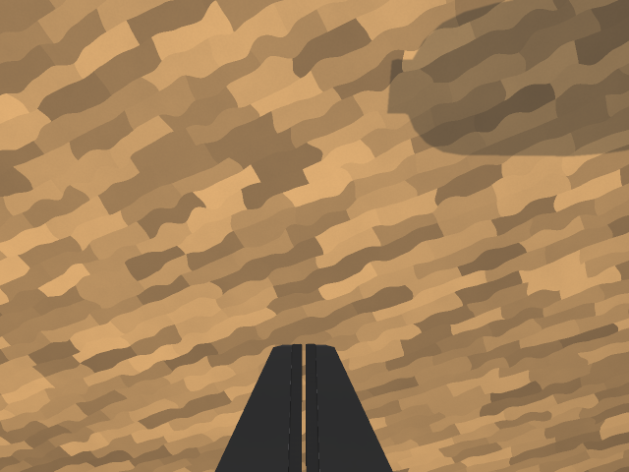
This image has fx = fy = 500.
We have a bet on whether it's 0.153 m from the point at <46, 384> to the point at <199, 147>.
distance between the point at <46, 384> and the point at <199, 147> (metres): 0.2
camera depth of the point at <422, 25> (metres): 0.213
